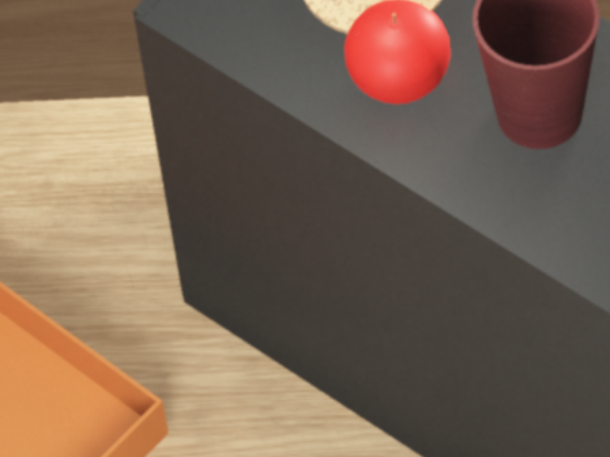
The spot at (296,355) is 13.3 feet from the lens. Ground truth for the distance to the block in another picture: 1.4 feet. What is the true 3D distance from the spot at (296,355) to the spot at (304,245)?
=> 0.7 feet
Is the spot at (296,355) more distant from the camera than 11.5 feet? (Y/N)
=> Y
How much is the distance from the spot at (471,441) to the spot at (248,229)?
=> It comes to 0.9 feet.
